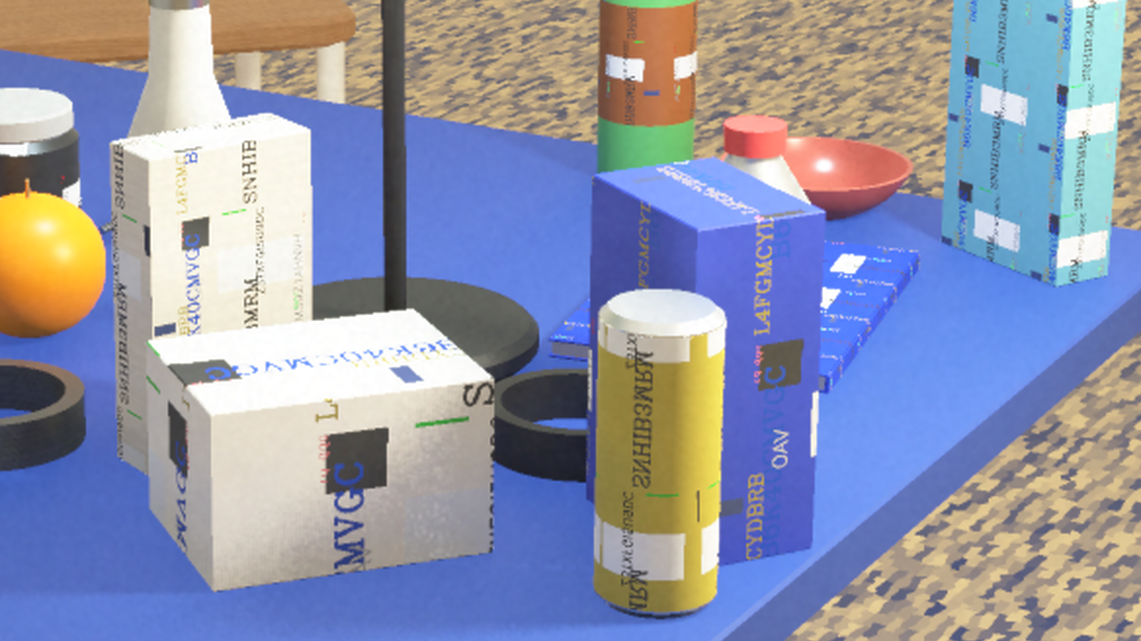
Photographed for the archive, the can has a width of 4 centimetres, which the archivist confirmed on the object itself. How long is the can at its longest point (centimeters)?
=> 11
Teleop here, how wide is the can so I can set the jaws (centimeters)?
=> 4
